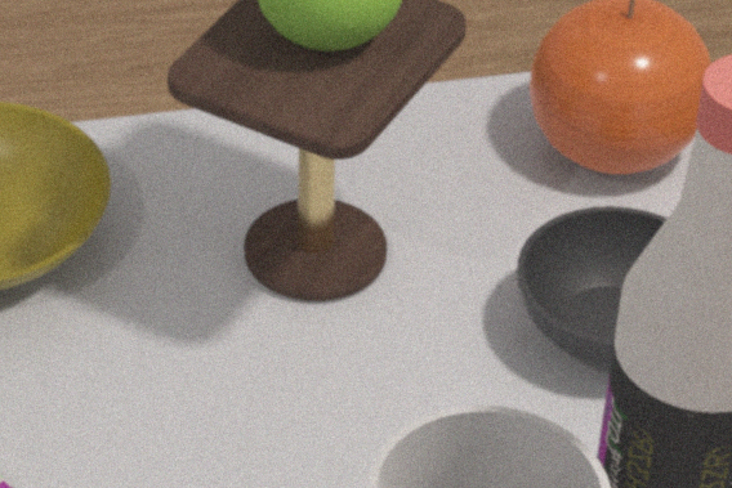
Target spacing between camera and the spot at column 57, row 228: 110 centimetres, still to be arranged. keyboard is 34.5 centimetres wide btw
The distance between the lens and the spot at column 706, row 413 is 75.5 centimetres.
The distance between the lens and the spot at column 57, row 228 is 97.6 centimetres.
